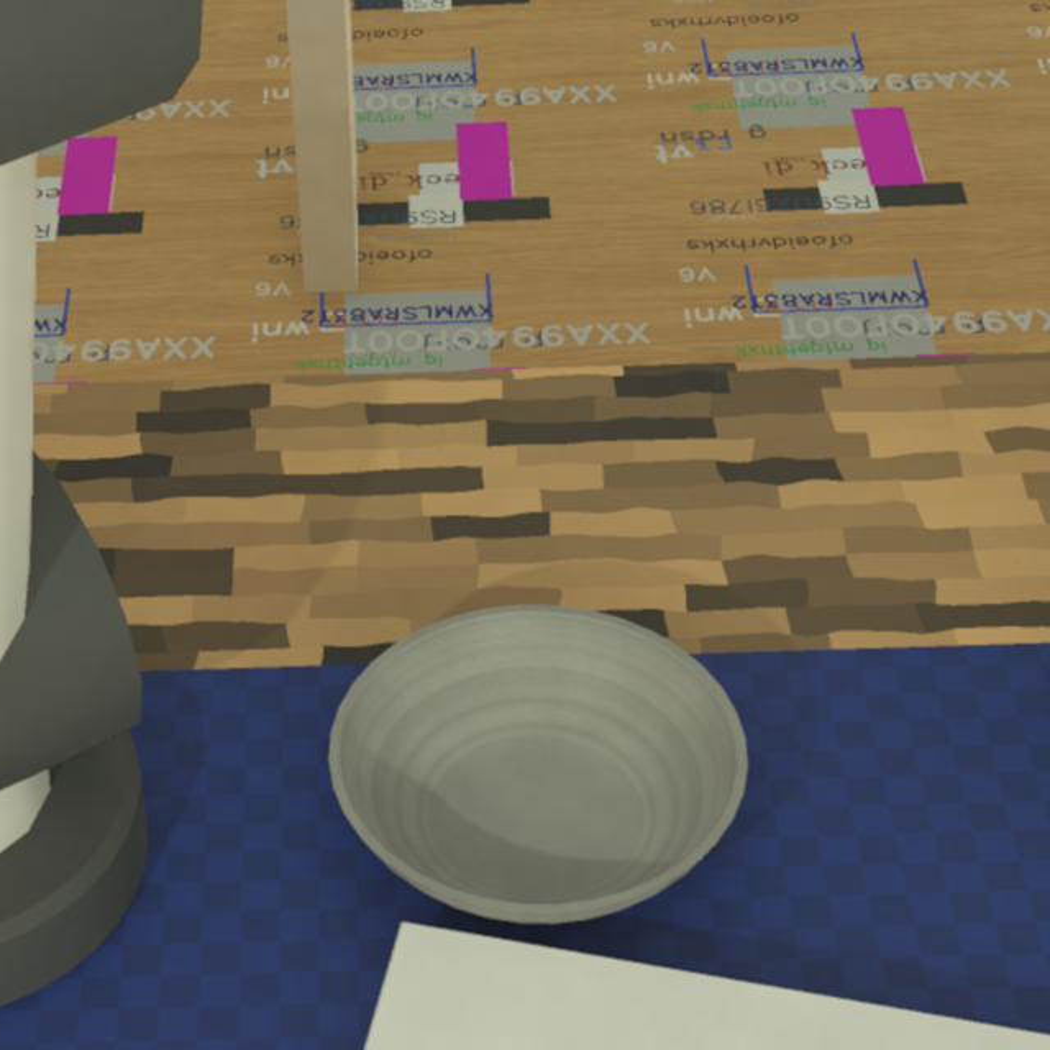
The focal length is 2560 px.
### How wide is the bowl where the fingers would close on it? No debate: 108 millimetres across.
108 millimetres

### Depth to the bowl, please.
approximately 701 millimetres

